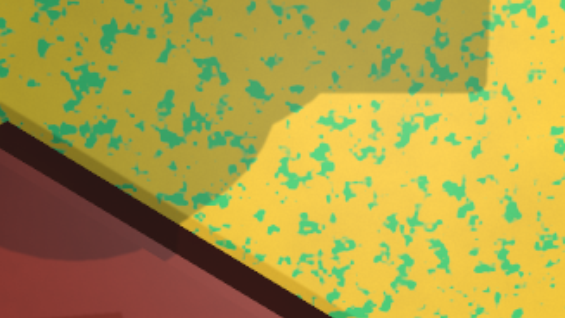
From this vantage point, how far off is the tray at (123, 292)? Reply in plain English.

Close to 26.4 centimeters.

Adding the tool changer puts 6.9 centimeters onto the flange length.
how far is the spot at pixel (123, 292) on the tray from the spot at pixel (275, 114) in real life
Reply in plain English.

Roughly 8.7 centimeters in a straight line.

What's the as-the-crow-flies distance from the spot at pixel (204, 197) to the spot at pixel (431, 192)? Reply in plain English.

8 centimeters

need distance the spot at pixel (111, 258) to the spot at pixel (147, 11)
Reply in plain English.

It's about 9 centimeters.

